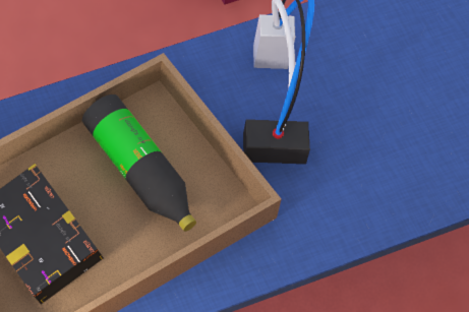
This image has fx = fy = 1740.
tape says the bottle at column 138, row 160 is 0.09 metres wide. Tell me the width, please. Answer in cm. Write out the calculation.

Actual span ≈ 9.0 cm (your figure)
No estimate is needed, so the answer is 9.0 cm.
